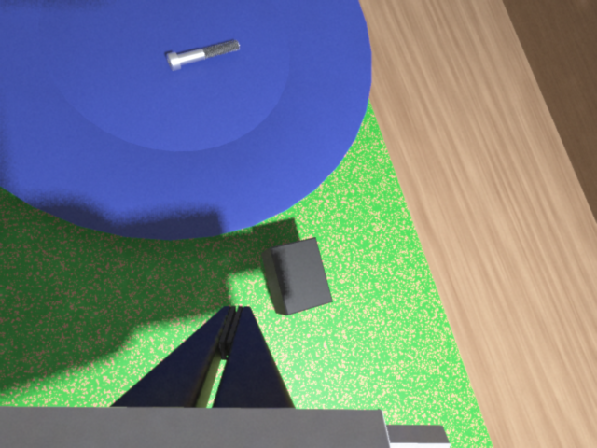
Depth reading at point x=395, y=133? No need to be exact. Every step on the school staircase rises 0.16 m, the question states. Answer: 0.25 m
